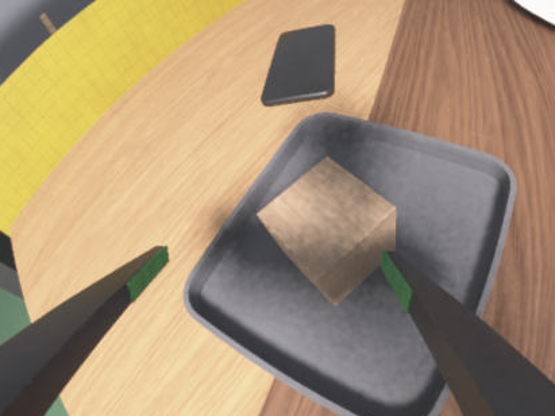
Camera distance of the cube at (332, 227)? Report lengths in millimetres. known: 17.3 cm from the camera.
173
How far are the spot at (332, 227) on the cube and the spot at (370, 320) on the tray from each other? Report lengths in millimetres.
74
